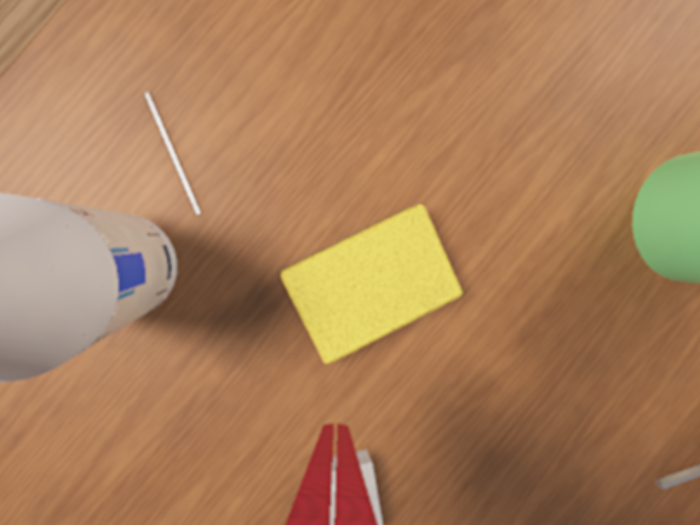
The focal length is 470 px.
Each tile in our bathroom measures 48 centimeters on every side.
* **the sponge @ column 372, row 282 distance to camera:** 27.6 centimeters.
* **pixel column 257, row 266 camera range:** 29.1 centimeters.
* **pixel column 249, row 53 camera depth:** 28.4 centimeters.
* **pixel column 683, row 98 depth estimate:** 33.3 centimeters.
